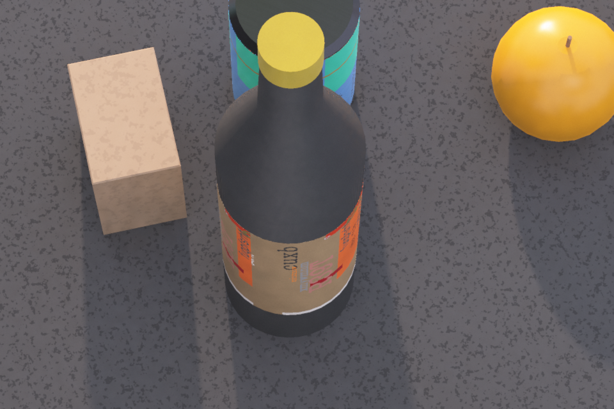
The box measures 5 centimetres across.
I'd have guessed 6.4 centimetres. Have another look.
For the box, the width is 5 centimetres.
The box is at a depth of 111.1 centimetres.
